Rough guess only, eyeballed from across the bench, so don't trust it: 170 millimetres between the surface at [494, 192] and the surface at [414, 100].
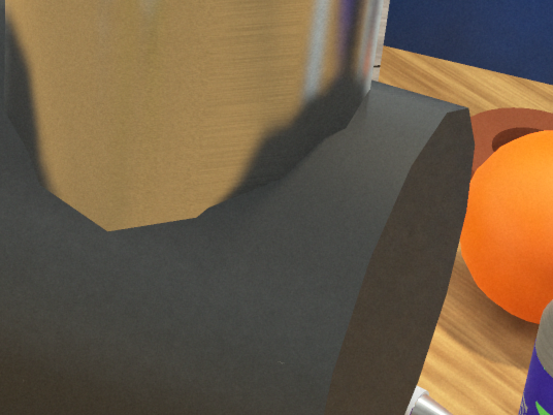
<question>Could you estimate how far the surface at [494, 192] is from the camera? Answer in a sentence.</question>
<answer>The camera is separated from the surface at [494, 192] by 570 millimetres.</answer>
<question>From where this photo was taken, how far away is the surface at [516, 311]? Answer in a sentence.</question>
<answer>The distance from the camera to the surface at [516, 311] is 580 millimetres.</answer>
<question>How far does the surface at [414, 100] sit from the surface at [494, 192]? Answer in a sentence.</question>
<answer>From the surface at [494, 192] to the surface at [414, 100] it is 231 millimetres.</answer>
